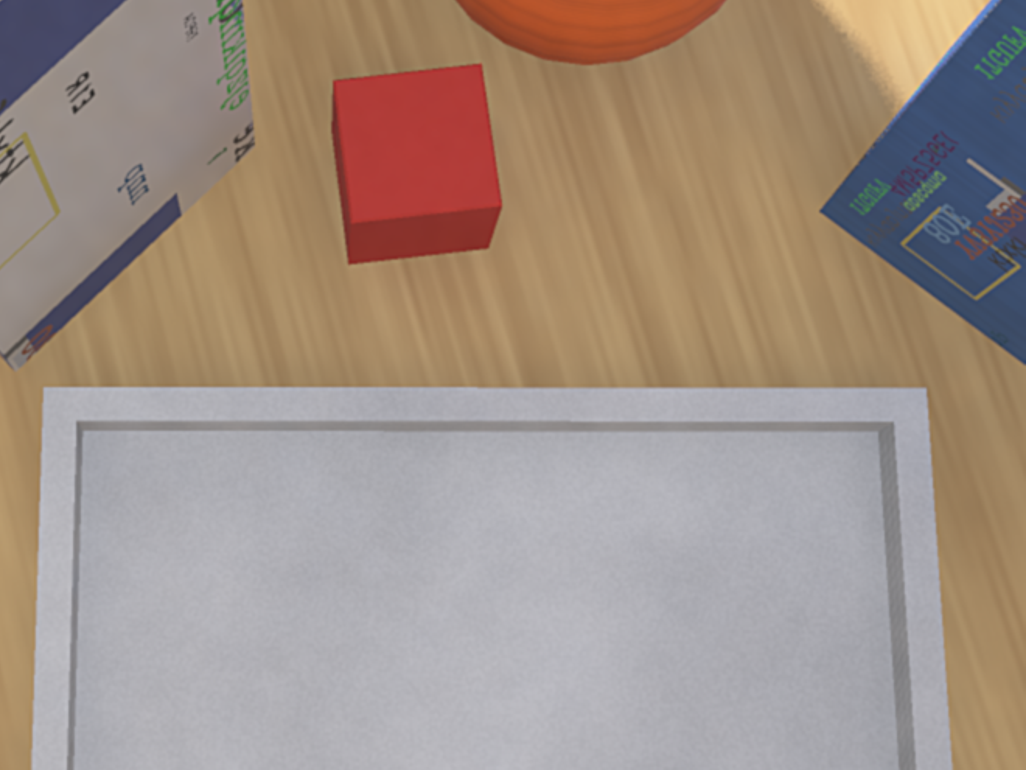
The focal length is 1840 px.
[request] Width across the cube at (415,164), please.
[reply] 27 mm
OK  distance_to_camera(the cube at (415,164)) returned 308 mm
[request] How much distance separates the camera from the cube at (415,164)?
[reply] 308 mm
